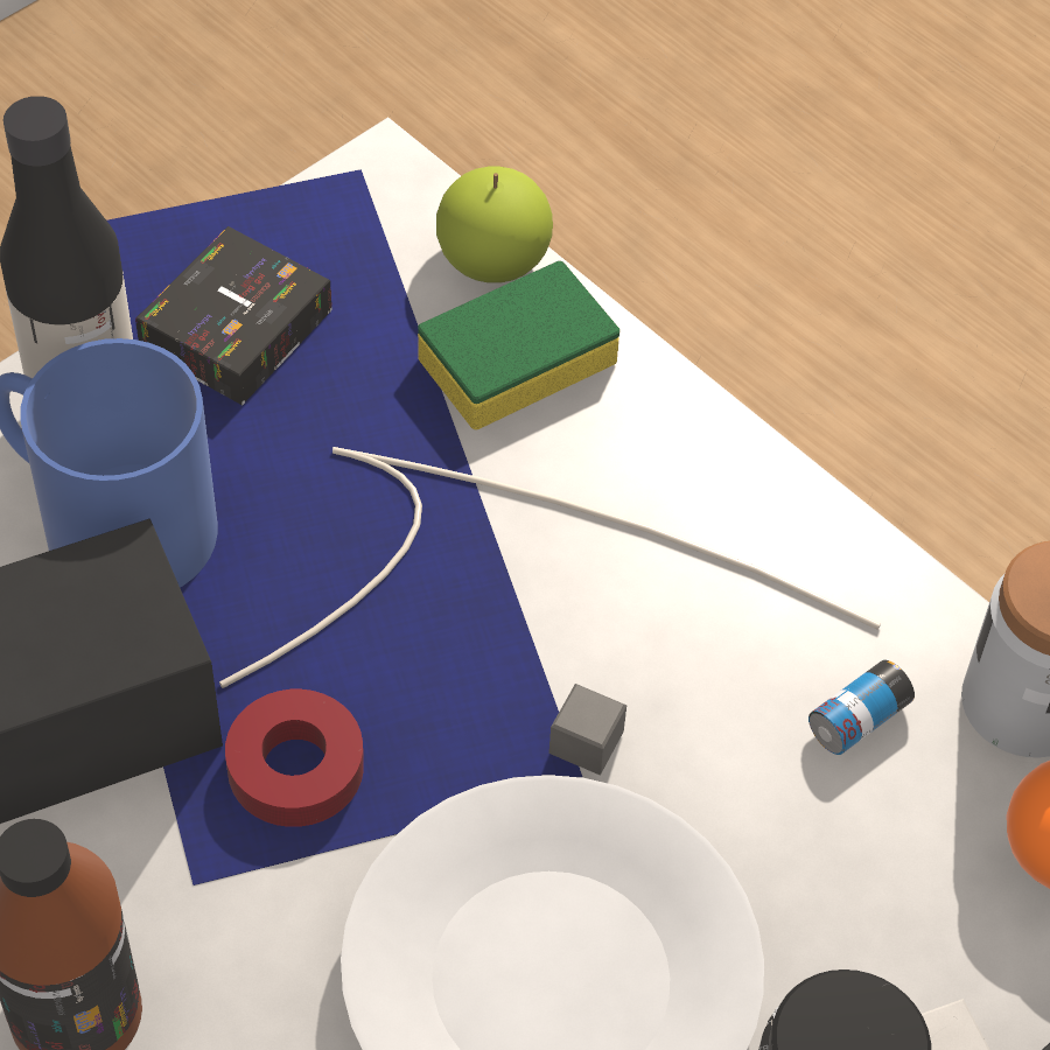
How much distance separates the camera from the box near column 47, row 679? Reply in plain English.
I'd say 1163 mm.
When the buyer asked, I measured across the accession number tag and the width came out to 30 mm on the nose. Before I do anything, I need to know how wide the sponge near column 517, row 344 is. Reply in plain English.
My estimate is 68 mm.
